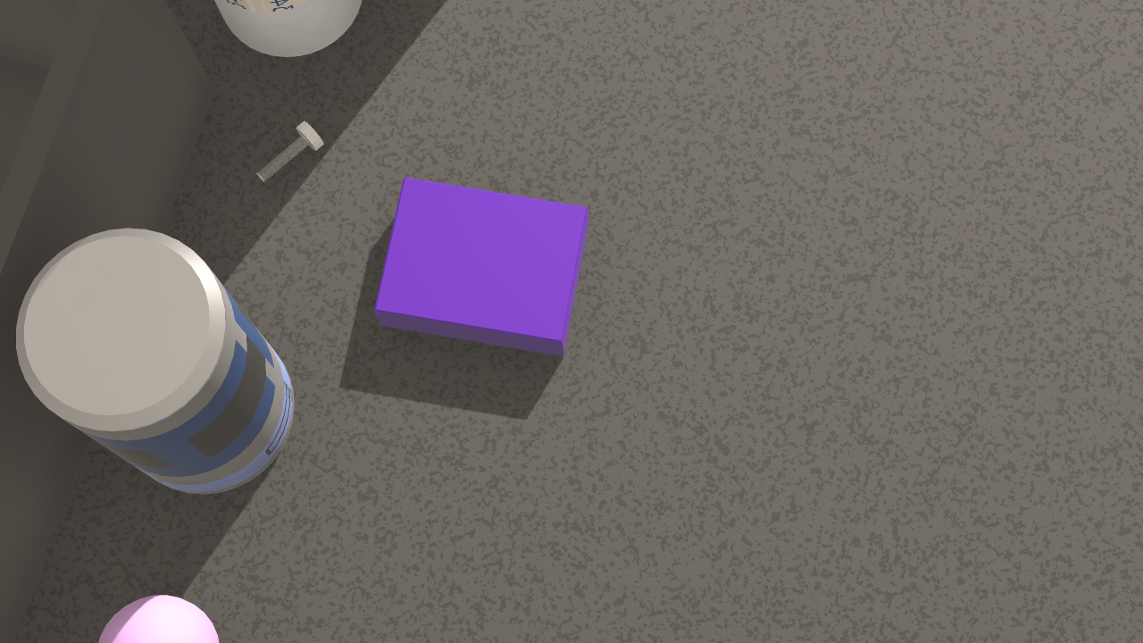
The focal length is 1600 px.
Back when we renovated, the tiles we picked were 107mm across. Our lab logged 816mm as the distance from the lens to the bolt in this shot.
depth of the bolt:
816mm.
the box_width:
94mm.
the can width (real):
82mm.
